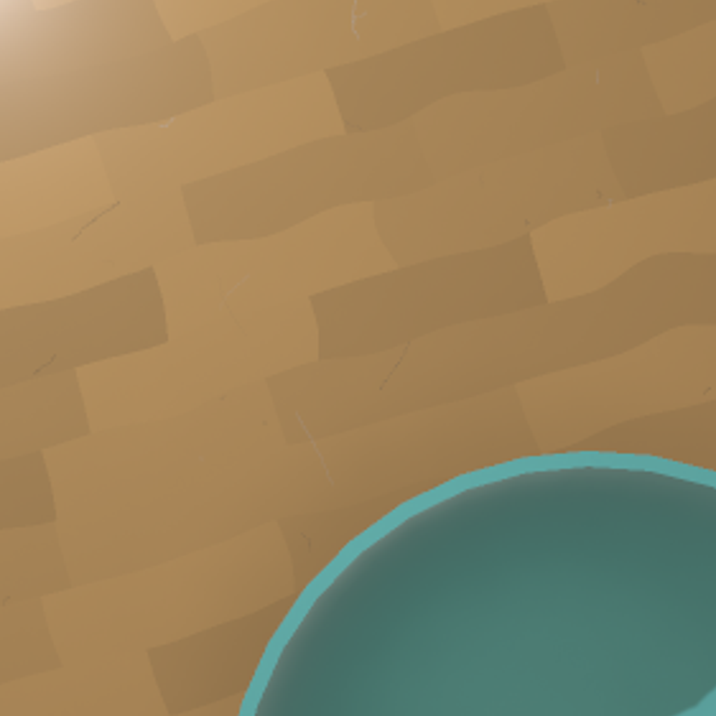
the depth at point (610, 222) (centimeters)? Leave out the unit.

23.9

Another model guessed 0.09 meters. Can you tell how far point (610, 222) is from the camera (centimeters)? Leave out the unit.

23.9

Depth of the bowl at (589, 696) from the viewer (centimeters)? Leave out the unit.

23.1

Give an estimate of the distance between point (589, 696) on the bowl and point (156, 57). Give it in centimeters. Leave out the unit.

18.8

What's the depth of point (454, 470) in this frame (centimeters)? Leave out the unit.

23.5

